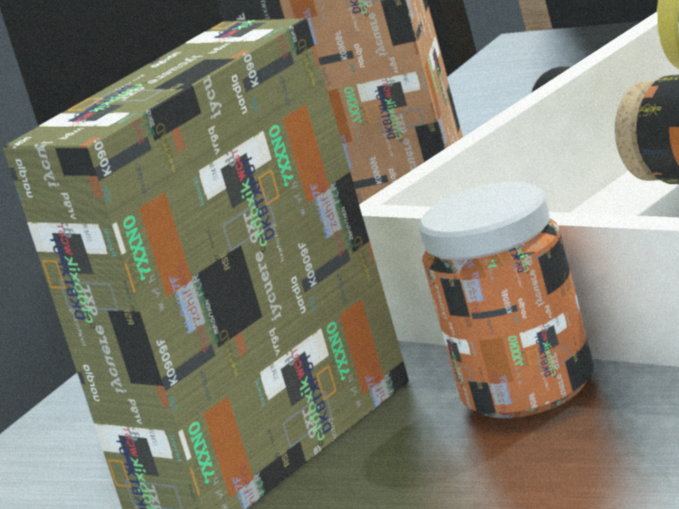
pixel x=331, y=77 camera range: 57 in.
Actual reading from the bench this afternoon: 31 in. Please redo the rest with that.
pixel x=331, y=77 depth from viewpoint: 31 in.
